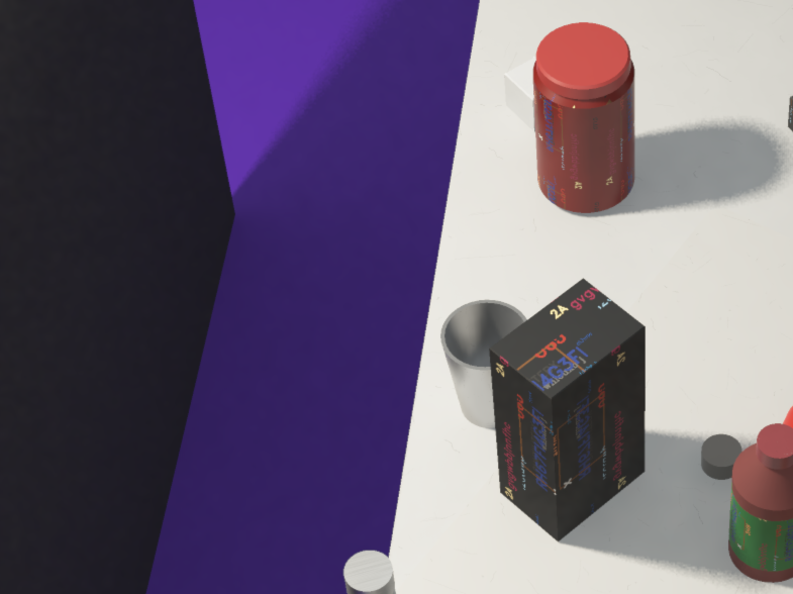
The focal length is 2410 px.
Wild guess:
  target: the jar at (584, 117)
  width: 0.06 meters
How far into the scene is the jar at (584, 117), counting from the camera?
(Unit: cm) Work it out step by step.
Actual size: about 7.8 cm
Endpoints: (534, 117), (633, 117)
Apparent size = 633 - 534 = 99 px
Distance = focal length * actual size / apparent size = 2410 * 7.8 / 99 = 189.9 cm
